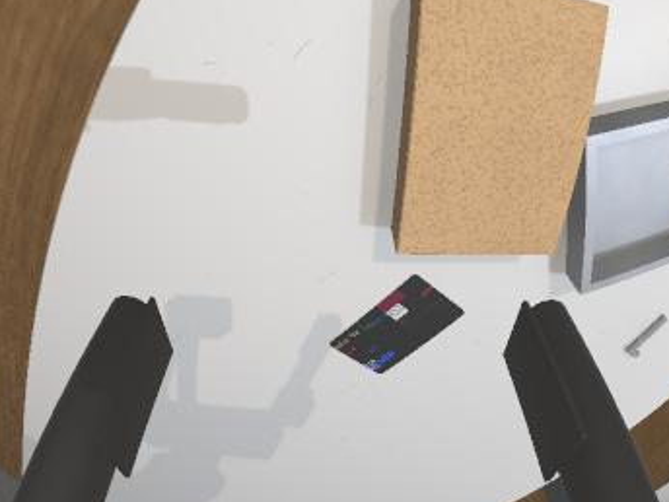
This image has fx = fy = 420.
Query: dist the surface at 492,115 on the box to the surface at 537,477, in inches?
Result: I get 19.6 in.
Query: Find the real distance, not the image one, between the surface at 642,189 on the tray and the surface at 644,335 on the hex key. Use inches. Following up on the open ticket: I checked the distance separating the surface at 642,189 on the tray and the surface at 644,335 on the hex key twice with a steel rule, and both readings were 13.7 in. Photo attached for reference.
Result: No need to estimate: it's 13.7 in.
